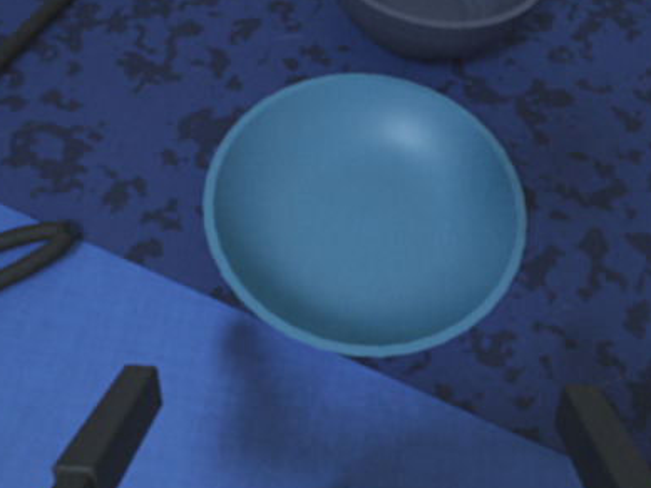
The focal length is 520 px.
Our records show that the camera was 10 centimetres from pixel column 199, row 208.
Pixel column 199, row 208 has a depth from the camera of 10 centimetres.
